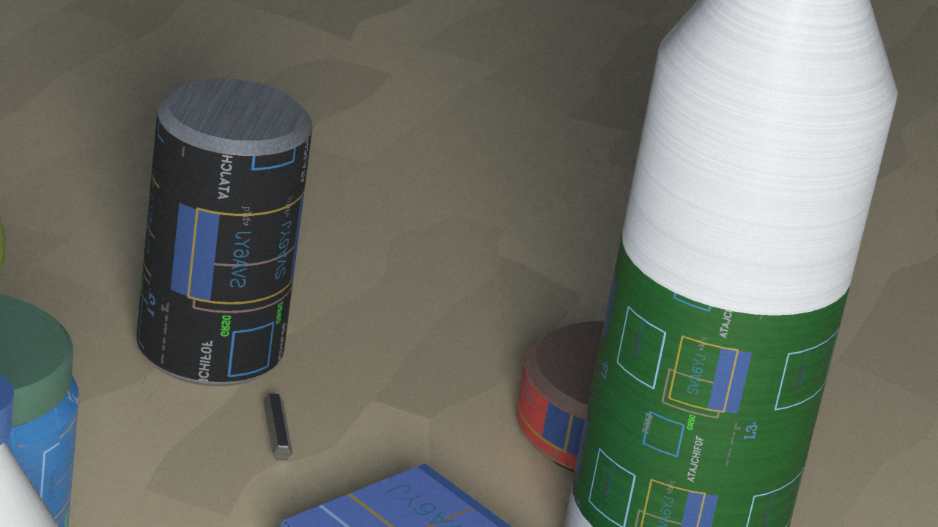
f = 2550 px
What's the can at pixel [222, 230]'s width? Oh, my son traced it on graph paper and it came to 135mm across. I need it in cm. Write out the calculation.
Physical size ≈ 13.5 cm (as stated)
So the width is 13.5 cm.
